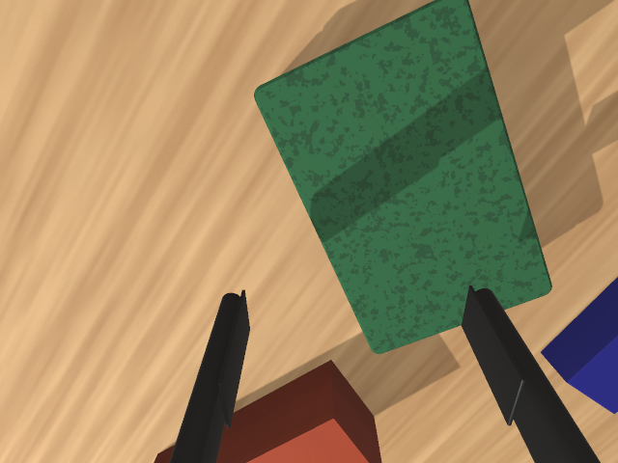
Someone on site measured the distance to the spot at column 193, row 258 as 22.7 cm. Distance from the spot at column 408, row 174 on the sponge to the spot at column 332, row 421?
12.6 cm

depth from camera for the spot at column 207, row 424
10.7 cm

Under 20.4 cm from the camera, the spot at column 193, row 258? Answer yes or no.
no

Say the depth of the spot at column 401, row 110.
16.5 cm

